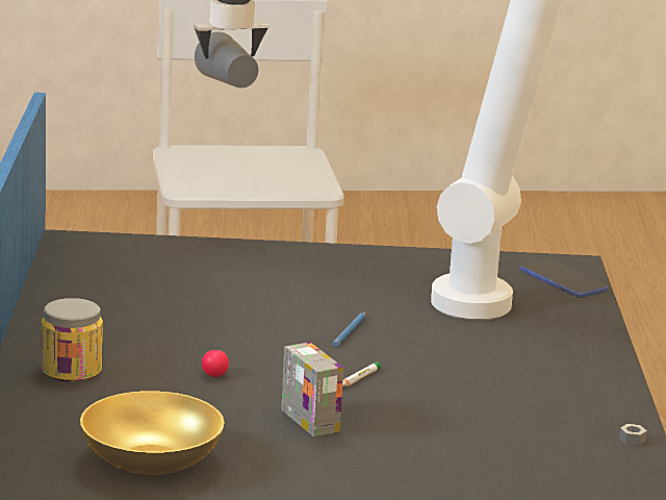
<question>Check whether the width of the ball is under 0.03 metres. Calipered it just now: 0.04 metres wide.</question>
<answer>no</answer>
